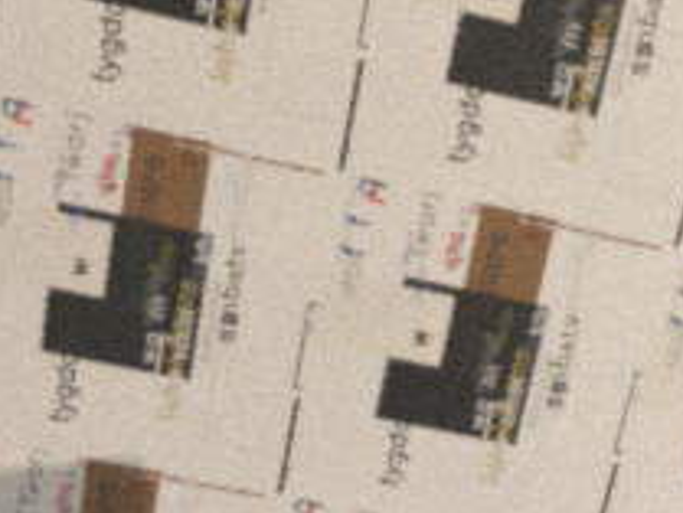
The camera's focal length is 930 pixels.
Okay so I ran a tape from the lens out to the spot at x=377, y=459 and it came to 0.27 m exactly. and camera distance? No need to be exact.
0.27 m
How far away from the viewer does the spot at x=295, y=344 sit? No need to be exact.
~0.27 m
